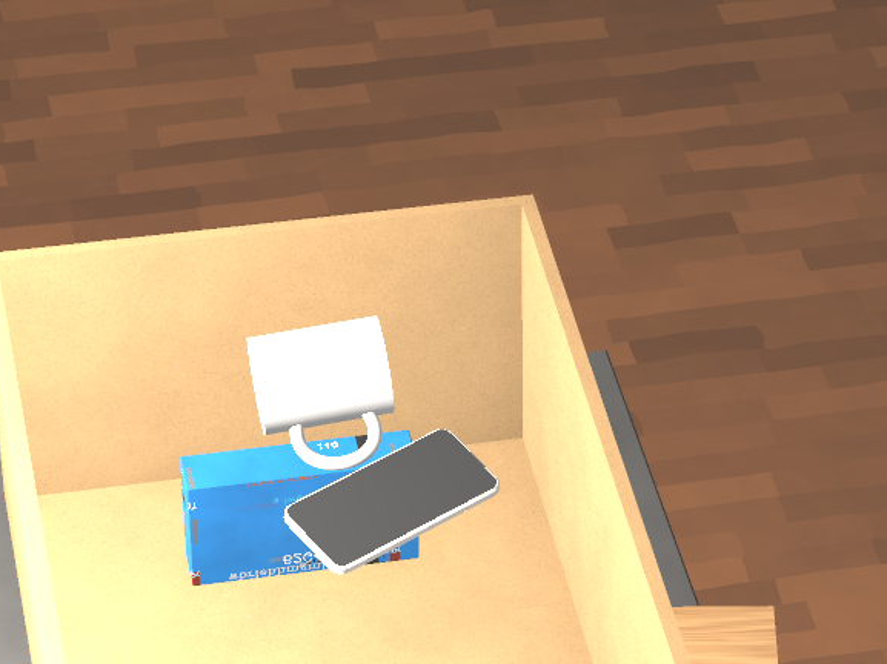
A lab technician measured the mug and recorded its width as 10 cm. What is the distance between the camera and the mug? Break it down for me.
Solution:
Real size ≈ 10.0 cm (your figure)
Edges: (259, 409), (391, 387)
Apparent size = sqrt((391 - 259)^2 + (409 - 387)^2) = 134 px
Focal length ≈ 4410 px
Distance = focal length * real size / apparent size = 4410 * 10.0 / 134 = 329.1 cm
